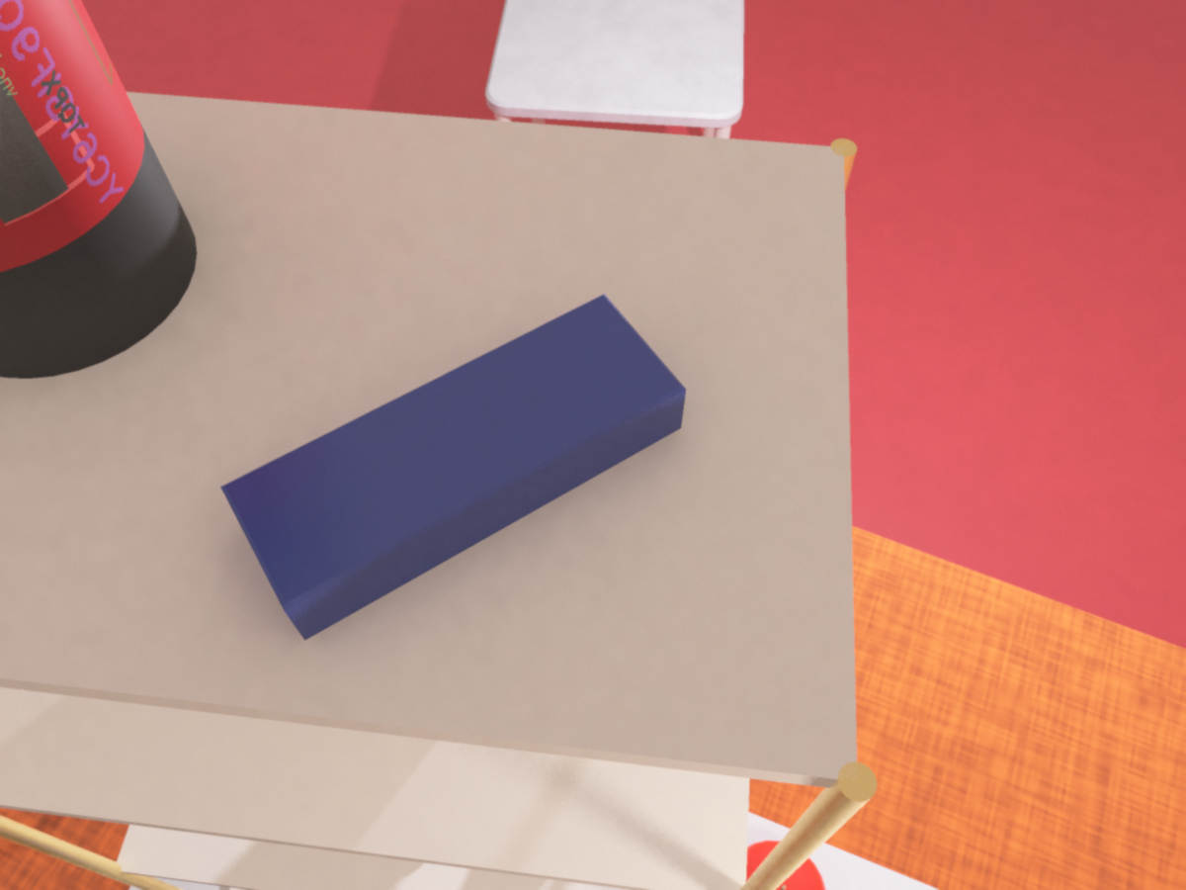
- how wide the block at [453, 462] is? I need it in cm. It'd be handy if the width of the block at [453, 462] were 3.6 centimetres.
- 4 centimetres
